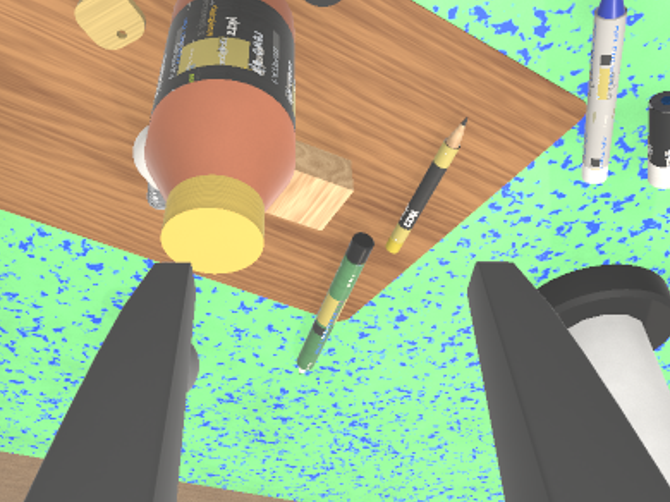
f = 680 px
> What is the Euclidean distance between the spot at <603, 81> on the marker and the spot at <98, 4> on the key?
206 mm
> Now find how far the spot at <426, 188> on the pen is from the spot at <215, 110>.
157 mm
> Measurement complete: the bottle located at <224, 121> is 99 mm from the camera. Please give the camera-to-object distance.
99 mm
